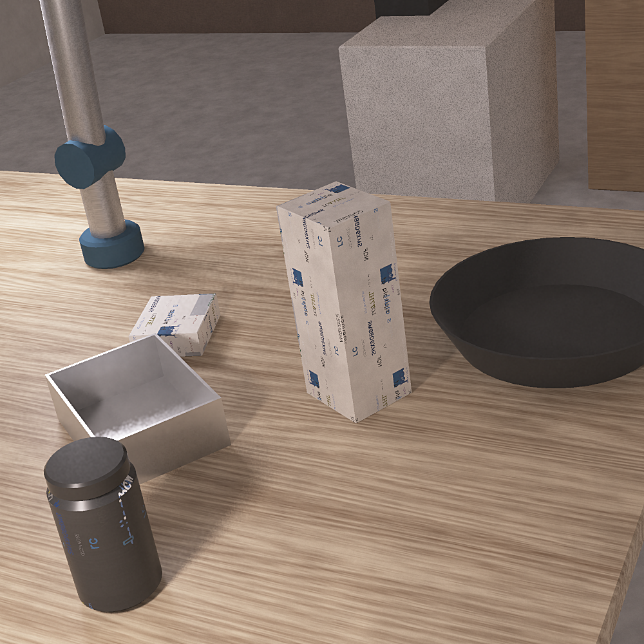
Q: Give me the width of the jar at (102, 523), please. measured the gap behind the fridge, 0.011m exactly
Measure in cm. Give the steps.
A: Depth ≈ 80.2 cm
Edge pixels: (59, 538), (145, 510)
Size in pixels = √((145 - 59)² + (538 - 510)²) = 90 px
Focal length ≈ 1120 px
Physical size = depth · size in pixels / focal length = 80.2 · 90 / 1120 = 6.4 cm
